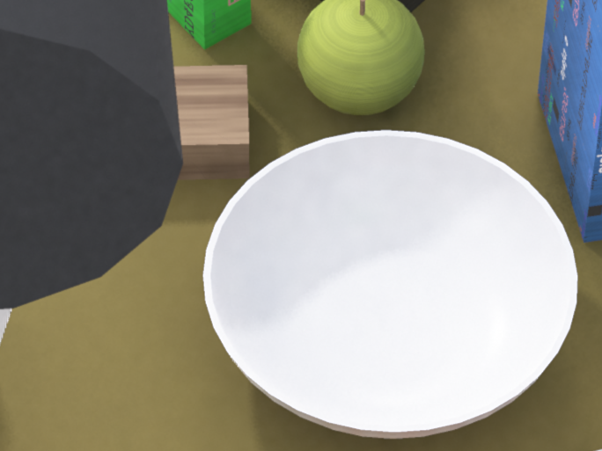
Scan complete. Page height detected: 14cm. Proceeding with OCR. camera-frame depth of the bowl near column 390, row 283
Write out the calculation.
Physical size ≈ 16.5 cm
Opposite edges: (204, 271), (576, 297)
Size in the image = √((576 − 204)² + (297 − 271)²) = 373 px
Focal length ≈ 3230 px
Distance = focal length × physical size / size in the image = 3230 × 16.5 / 373 = 142.9 cm
